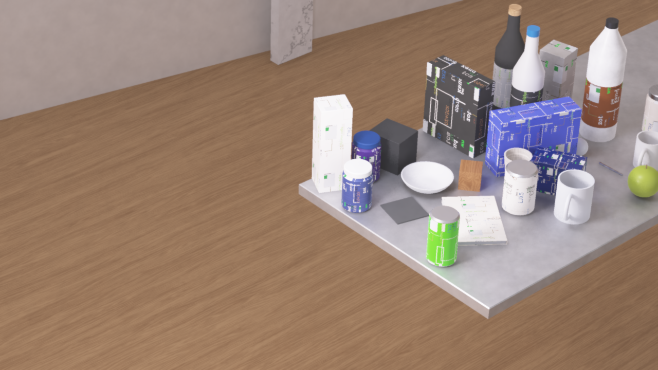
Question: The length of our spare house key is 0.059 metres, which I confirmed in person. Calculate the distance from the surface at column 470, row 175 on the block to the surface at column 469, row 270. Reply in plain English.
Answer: The Euclidean distance from the surface at column 470, row 175 on the block to the surface at column 469, row 270 measures 0.32 metres.

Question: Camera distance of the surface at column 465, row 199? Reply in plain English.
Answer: The range from the camera to the surface at column 465, row 199 is 3.92 metres.

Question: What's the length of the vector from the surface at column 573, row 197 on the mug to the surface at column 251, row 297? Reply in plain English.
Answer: A string stretched from the surface at column 573, row 197 on the mug to the surface at column 251, row 297 would measure 1.51 metres.

